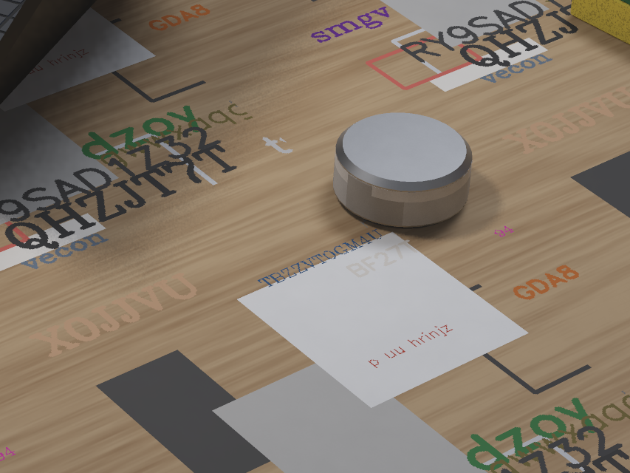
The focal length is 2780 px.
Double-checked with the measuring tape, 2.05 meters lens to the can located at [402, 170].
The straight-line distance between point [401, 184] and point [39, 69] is 0.35 meters.
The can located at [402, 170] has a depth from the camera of 2.05 meters.
